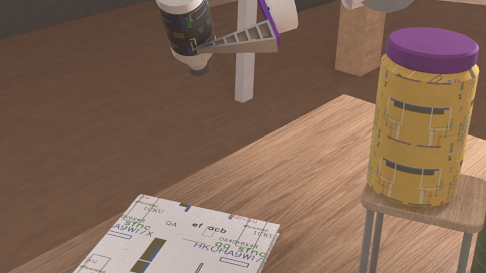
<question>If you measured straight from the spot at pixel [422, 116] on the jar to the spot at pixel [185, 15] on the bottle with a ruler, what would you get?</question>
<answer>36.7 cm</answer>
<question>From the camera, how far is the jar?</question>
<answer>55.2 cm</answer>
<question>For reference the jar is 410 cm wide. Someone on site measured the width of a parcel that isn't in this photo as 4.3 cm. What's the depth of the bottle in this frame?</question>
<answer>85.2 cm</answer>
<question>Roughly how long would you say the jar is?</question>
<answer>14.5 cm</answer>
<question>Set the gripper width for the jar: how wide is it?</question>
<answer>Roughly 7.2 cm. The 410 cm figure must have the wrong number or unit.</answer>
